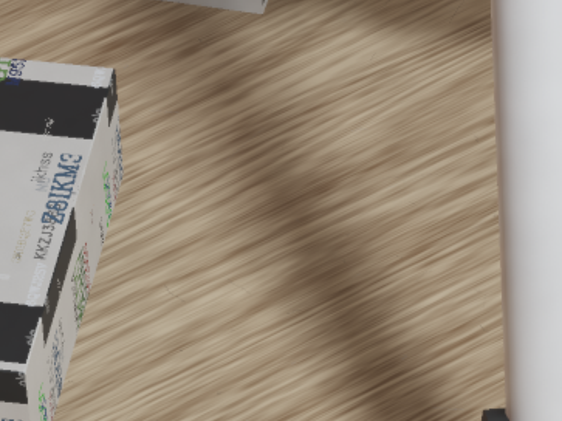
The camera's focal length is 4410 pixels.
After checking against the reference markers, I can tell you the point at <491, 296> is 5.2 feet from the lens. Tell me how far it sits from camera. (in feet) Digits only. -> 5.2
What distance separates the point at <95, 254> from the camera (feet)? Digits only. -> 5.2
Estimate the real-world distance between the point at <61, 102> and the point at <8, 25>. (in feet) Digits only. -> 0.4
